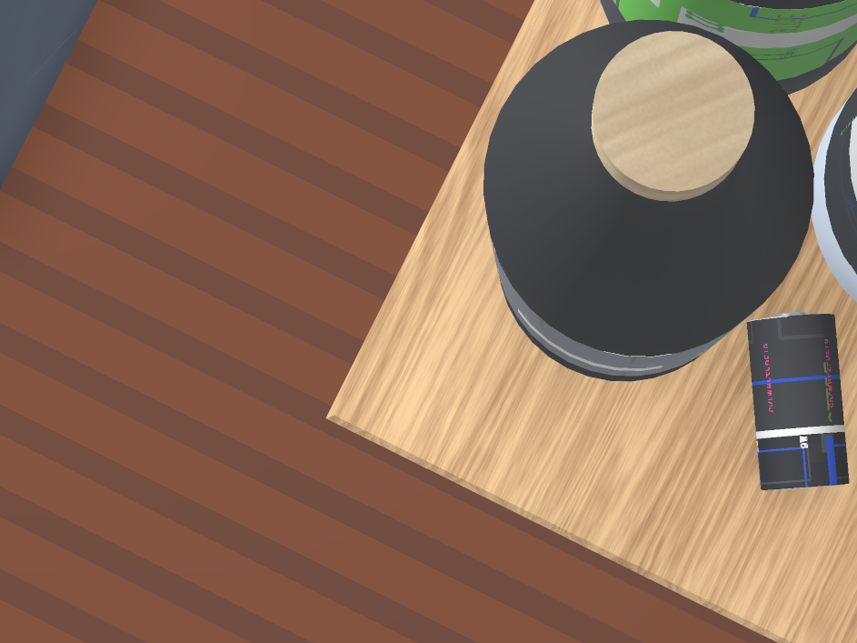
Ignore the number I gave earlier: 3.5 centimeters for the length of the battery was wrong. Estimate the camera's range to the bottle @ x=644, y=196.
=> 49.7 centimeters
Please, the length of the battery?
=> 5.1 centimeters
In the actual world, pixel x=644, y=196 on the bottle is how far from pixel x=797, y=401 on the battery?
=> 26.6 centimeters
